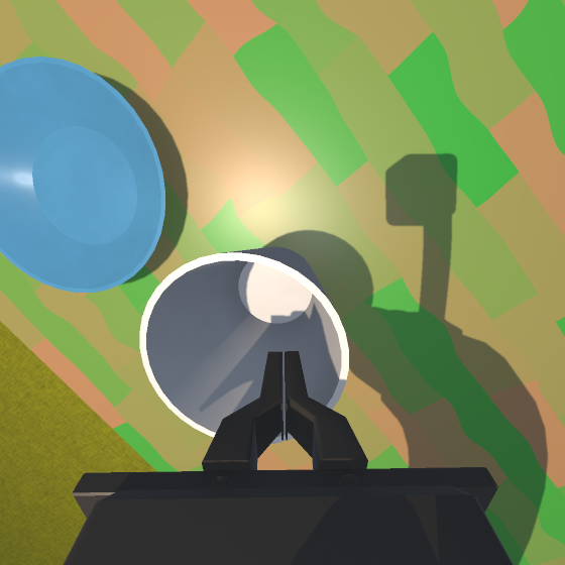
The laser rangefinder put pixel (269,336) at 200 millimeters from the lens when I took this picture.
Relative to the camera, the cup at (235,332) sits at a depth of 189 millimeters.
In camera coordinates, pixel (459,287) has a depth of 196 millimeters.
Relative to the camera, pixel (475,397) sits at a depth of 217 millimeters.
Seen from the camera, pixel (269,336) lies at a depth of 200 millimeters.
